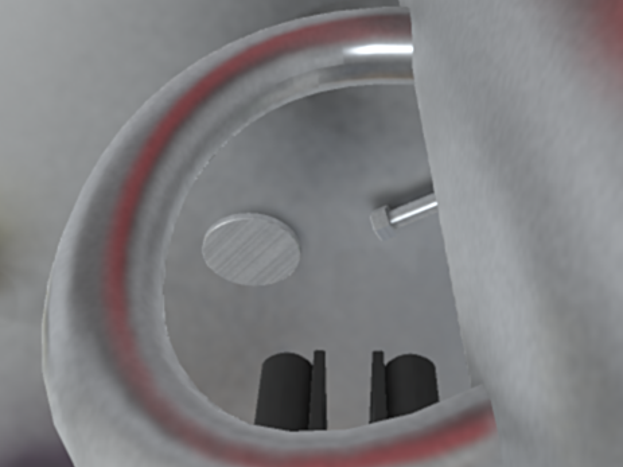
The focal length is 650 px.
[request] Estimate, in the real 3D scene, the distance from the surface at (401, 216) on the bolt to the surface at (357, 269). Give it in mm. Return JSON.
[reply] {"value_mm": 23}
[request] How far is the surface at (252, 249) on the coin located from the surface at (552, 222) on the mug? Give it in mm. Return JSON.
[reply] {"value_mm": 114}
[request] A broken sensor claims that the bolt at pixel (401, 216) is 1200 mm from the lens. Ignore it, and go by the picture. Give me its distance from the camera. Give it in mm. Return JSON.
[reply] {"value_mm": 133}
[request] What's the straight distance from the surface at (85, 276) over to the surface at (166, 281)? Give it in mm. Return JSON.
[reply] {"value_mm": 102}
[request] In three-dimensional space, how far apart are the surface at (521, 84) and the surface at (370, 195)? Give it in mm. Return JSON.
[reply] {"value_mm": 95}
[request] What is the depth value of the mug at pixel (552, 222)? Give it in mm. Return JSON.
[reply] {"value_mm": 34}
